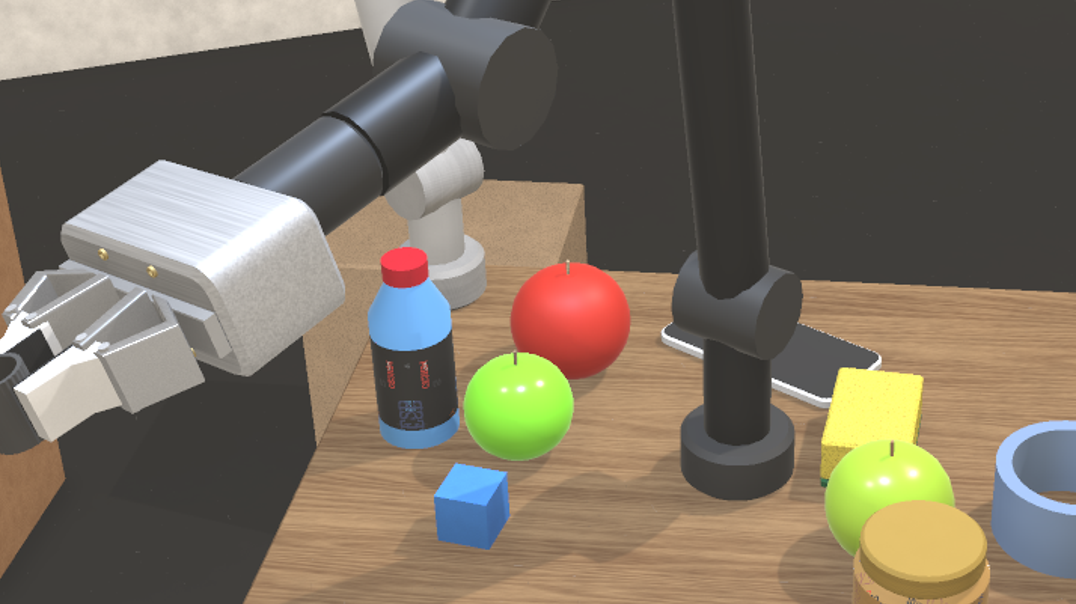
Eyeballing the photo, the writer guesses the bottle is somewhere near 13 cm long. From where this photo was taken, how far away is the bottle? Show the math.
Physical size ≈ 13.9 cm
Opposite edges: (403, 247), (421, 448)
Apparent size = √((421 - 403)² + (448 - 247)²) = 202 px
Focal length ≈ 1880 px
Depth = focal length · physical size / apparent size = 1880 · 13.9 / 202 = 129.4 cm
